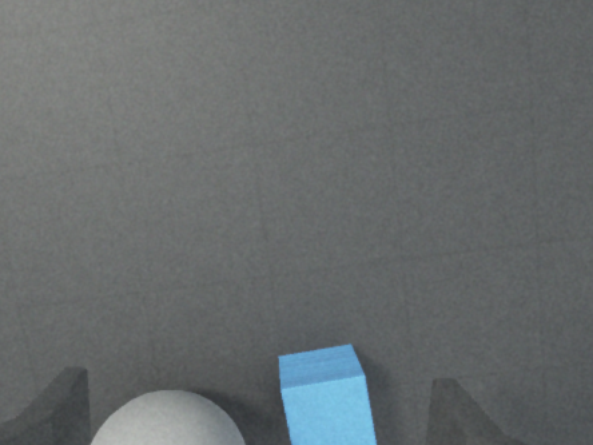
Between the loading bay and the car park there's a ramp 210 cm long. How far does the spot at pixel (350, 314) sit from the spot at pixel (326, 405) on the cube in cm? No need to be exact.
4 cm
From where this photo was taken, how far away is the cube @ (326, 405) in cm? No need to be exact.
20 cm
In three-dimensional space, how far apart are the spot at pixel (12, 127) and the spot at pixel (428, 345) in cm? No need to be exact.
20 cm
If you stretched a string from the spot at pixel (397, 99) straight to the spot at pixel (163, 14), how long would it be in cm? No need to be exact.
10 cm
